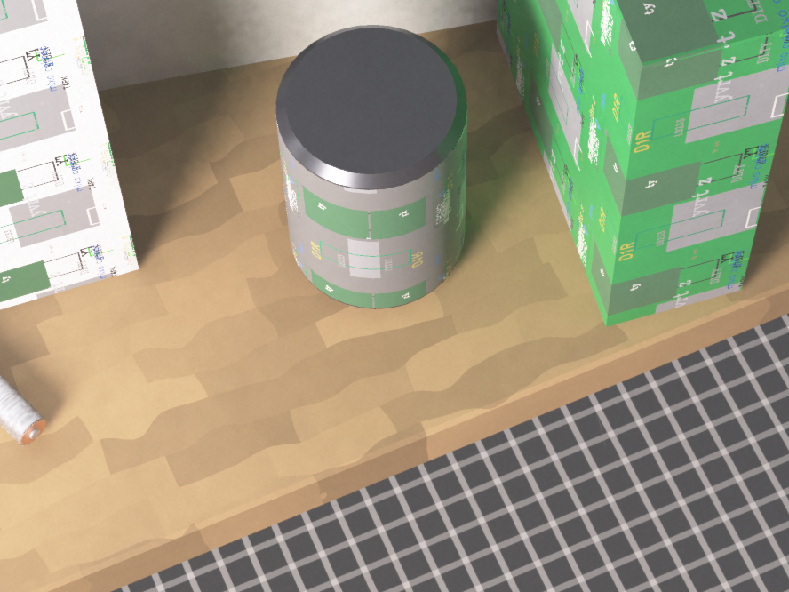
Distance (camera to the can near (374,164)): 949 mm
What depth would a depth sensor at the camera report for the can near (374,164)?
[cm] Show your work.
Depth = 94.9 cm (your figure)
No estimate is needed, so the answer is 94.9 cm.
